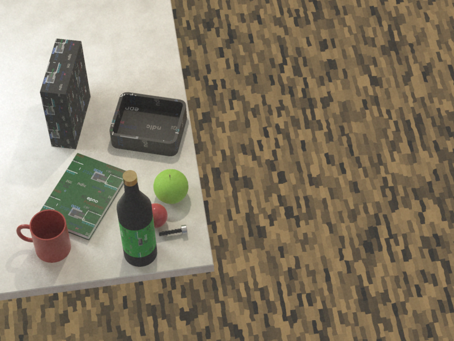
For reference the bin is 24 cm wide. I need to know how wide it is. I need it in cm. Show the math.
True span ~ 24.0 cm (your figure)
No estimate is needed, so the answer is 24.0 cm.
